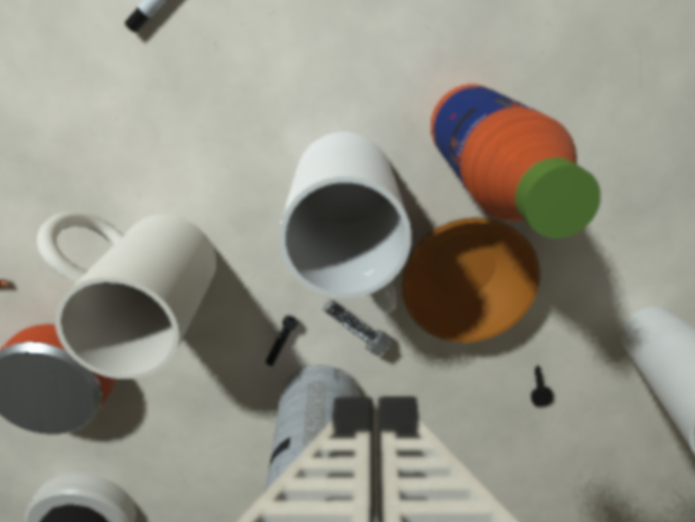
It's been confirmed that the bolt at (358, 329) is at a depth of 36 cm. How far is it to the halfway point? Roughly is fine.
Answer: 18 cm
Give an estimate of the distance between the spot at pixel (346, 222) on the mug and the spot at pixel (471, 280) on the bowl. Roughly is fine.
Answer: 9 cm
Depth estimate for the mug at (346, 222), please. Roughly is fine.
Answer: 34 cm
